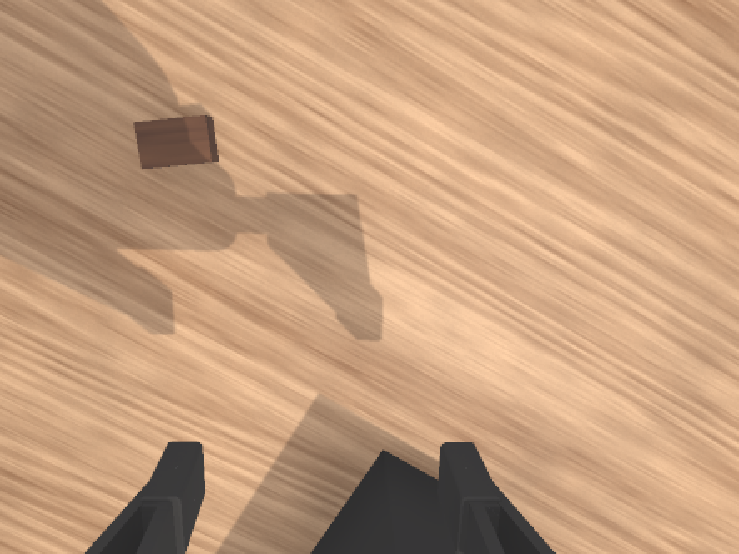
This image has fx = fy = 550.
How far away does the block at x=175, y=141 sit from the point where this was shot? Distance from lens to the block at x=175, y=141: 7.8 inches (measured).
According to the information above, 7.8 inches.
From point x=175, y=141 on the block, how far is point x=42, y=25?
I get 2.6 inches.
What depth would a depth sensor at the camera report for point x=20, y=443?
That's 9.2 inches.
